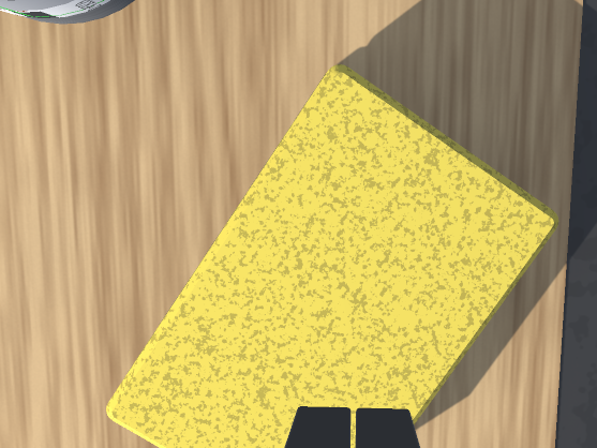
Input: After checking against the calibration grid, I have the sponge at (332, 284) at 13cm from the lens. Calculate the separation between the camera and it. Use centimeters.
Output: 13 centimeters
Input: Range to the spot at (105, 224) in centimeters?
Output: 14.9 centimeters
